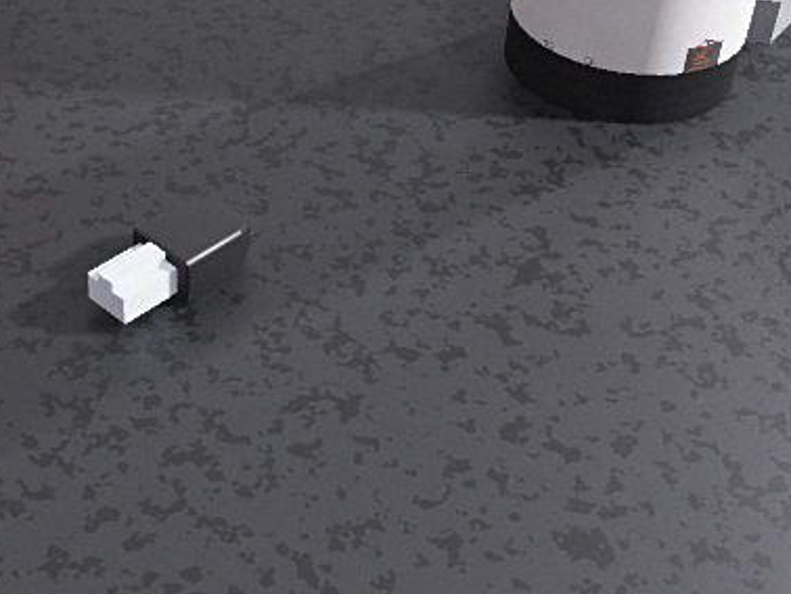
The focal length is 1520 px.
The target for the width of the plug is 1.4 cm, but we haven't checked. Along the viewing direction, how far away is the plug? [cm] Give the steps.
Physical size ≈ 1.9 cm
Edge pixels: (149, 222), (193, 300)
Size in pixels = √((193 − 149)² + (300 − 222)²) = 90 px
Distance from the camera = focal length × physical size / size in pixels = 1520 × 1.9 / 90 = 32.1 cm
